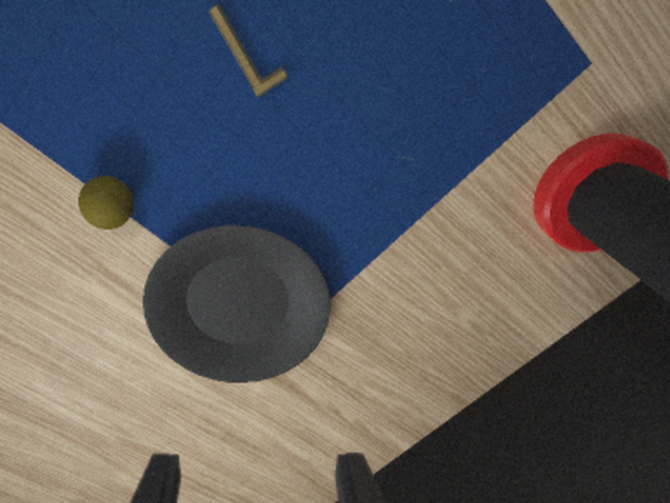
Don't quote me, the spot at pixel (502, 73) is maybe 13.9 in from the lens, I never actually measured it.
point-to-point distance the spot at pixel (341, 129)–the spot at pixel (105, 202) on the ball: 7.1 in.
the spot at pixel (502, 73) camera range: 14.7 in.
